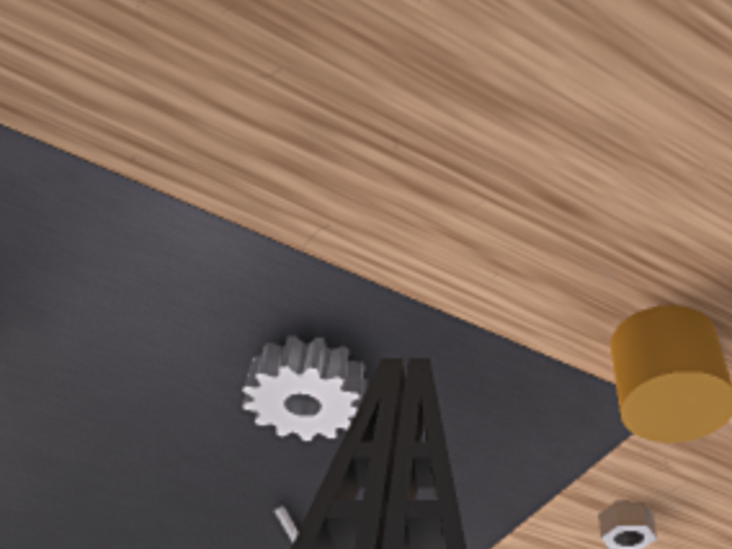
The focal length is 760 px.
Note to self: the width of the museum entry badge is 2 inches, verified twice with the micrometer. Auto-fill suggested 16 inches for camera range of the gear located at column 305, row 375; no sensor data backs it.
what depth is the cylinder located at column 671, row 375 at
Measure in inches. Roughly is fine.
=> 11 inches
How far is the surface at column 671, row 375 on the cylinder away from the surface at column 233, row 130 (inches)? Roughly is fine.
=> 7 inches
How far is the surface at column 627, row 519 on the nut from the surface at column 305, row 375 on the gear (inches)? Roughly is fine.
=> 8 inches
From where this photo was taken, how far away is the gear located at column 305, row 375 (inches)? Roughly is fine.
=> 13 inches
